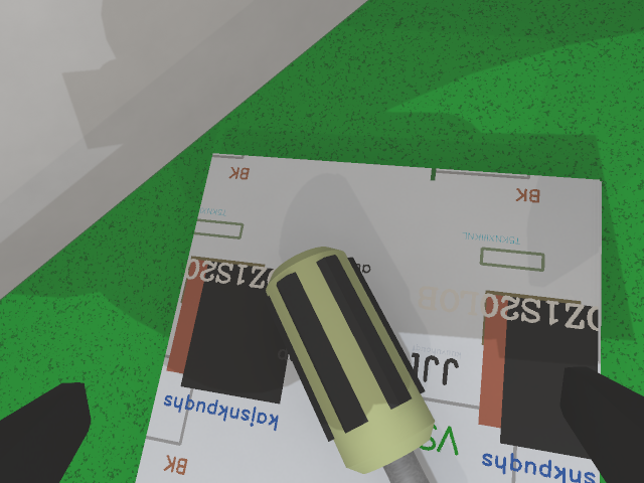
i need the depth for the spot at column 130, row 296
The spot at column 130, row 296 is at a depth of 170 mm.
170 mm
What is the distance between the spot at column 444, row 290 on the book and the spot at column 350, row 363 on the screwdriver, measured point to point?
~41 mm
